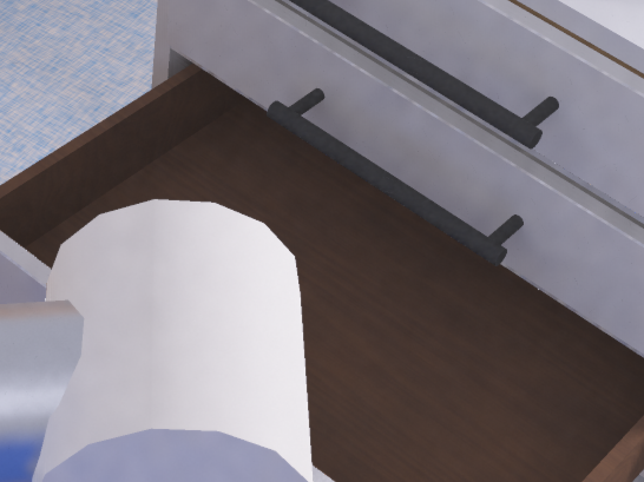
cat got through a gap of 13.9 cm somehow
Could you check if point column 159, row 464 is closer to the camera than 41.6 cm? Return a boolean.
false
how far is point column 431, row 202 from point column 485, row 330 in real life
13.8 cm
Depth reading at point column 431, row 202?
90.2 cm
